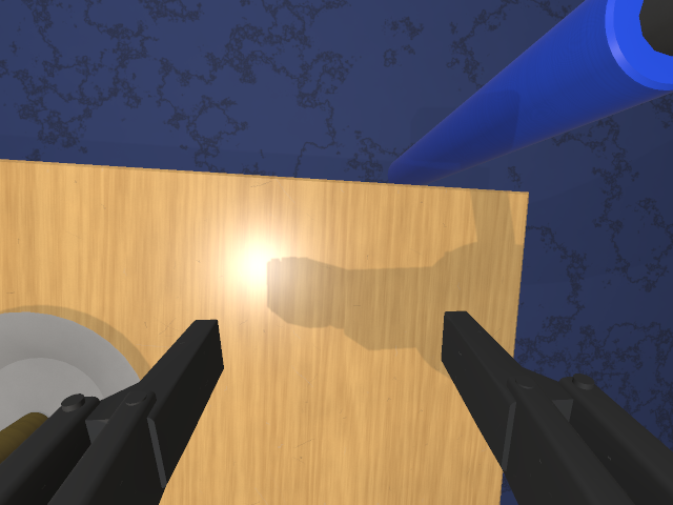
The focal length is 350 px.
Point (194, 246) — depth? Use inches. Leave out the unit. 9.3
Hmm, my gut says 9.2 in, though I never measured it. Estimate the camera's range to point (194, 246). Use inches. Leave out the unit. 9.3
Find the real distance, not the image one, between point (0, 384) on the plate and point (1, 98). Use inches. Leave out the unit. 38.7
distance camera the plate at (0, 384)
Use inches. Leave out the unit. 9.1
